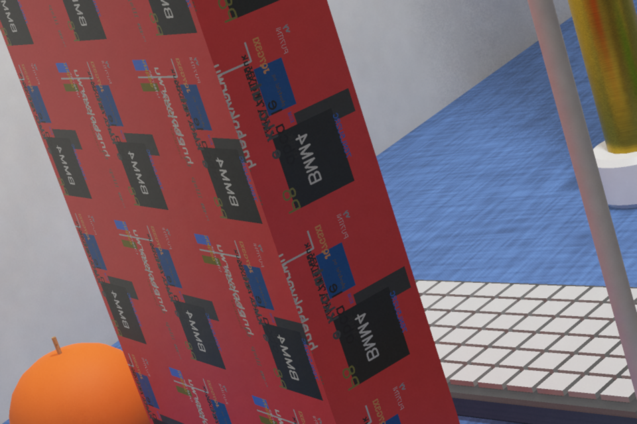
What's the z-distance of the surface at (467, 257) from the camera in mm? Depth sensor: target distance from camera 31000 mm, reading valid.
About 976 mm, going by the photo. Is 31000 mm a typo?
